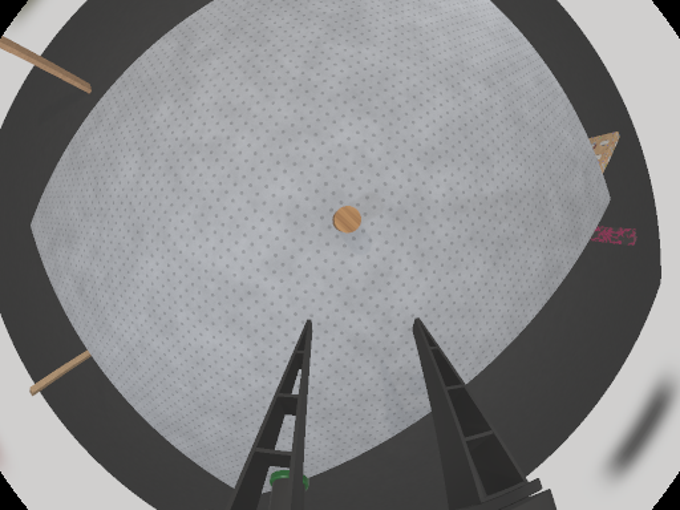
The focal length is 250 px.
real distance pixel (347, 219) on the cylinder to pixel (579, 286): 2.454 metres
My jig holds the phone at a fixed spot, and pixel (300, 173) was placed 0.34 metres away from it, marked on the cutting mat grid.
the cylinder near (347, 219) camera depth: 0.301 metres
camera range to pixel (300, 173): 0.34 metres
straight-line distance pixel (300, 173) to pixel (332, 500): 2.727 metres
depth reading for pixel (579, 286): 1.494 metres
